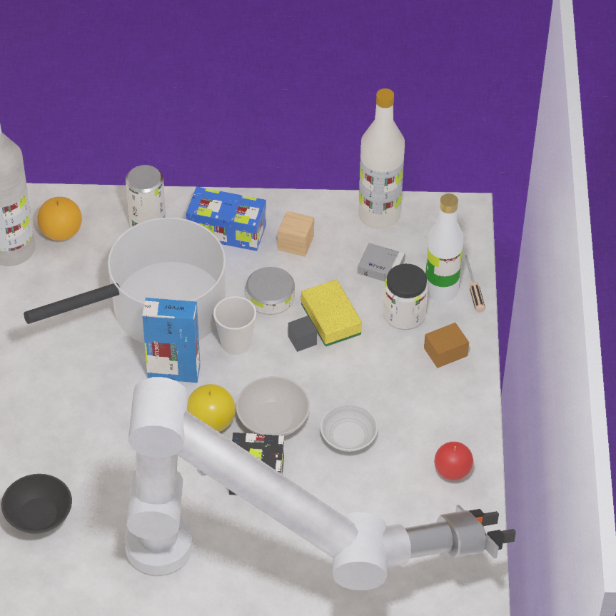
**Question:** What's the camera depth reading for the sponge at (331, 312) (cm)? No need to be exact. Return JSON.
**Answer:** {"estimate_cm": 362}

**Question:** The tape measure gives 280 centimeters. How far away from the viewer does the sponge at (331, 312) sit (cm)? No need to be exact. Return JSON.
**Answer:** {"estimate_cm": 280}

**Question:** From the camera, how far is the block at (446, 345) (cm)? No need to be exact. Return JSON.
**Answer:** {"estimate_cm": 276}

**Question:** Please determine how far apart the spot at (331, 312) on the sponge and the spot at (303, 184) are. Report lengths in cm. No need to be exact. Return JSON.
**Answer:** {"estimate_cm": 96}

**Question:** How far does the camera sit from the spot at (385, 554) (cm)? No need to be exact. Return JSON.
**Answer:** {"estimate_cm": 244}

